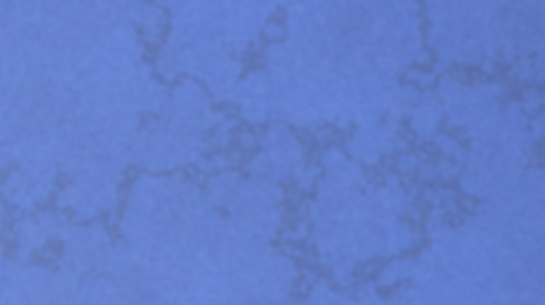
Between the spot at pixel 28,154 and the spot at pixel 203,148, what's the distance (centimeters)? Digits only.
5.8
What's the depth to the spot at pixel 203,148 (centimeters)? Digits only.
37.2
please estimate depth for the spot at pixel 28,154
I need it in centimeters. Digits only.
37.7
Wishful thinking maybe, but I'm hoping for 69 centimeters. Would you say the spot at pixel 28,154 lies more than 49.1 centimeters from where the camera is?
No
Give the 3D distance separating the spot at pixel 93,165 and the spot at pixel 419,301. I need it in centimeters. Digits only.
11.9
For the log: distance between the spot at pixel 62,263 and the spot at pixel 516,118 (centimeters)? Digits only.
16
